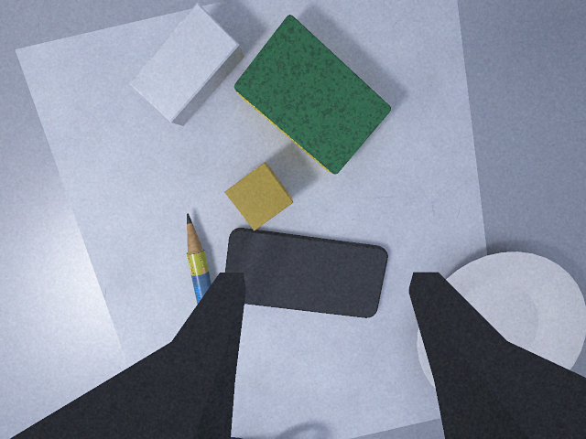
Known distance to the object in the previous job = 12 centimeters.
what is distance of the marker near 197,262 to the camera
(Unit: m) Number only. 0.309
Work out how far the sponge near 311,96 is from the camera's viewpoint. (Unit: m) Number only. 0.272
